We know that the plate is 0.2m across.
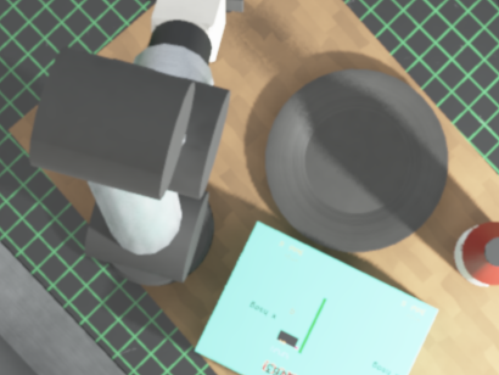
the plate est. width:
0.2m.
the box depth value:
1.92m.
